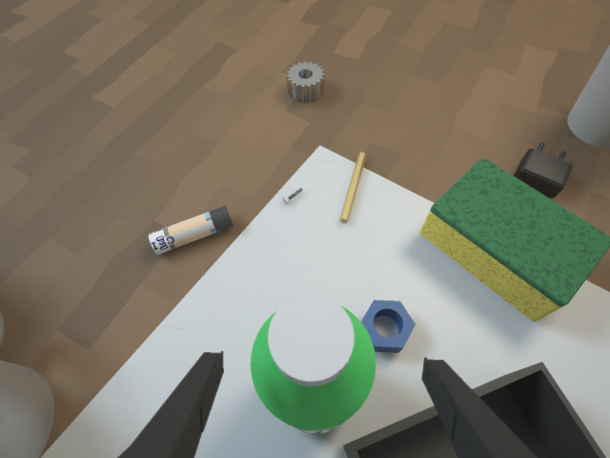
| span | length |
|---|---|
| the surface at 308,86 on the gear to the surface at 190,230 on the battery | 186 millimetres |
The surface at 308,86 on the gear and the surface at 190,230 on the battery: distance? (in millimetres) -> 186 millimetres
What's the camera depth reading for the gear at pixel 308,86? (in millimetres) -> approx. 367 millimetres
